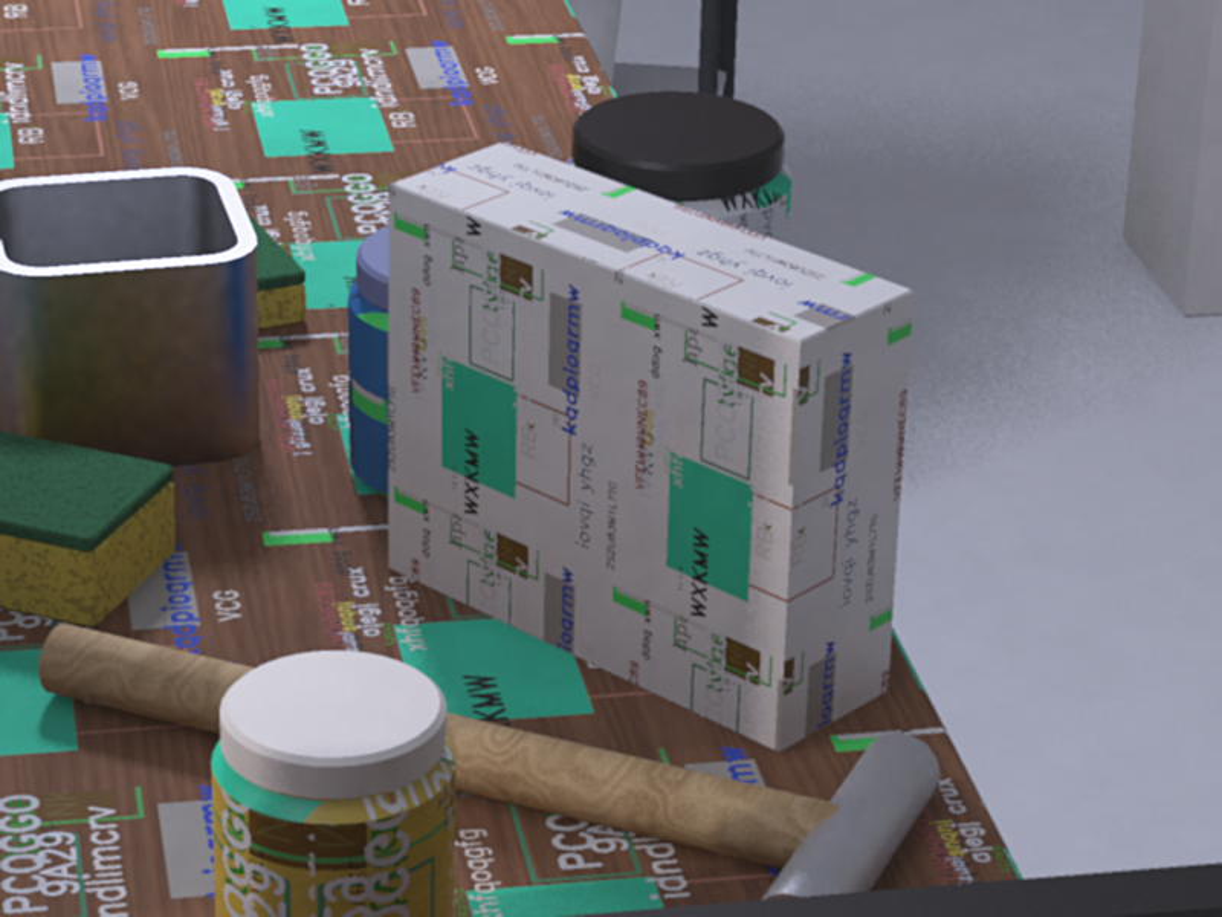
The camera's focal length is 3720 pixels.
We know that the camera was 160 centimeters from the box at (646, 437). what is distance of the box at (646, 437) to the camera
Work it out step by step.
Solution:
Depth = 160.0 cm (given)
So the depth is 160.0 cm.
